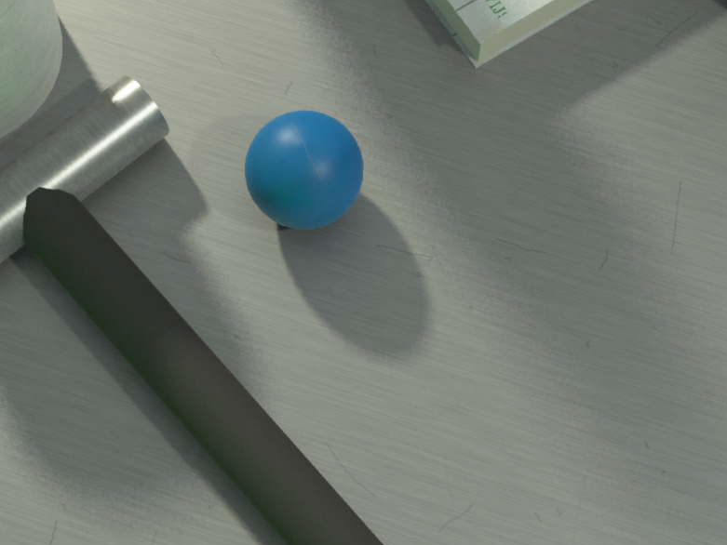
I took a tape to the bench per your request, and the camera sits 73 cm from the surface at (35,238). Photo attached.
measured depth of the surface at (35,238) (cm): 73
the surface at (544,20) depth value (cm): 78
